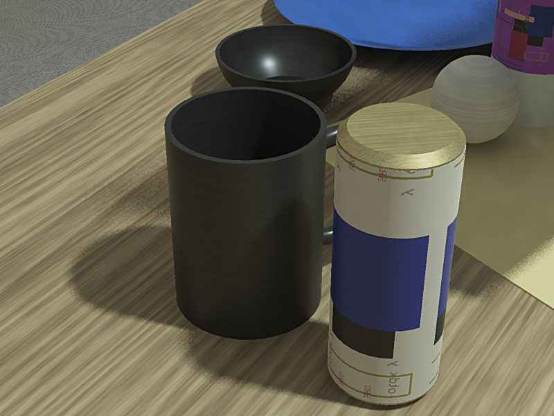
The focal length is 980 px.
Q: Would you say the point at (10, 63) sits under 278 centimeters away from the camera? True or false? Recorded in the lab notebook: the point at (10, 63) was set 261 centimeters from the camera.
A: True
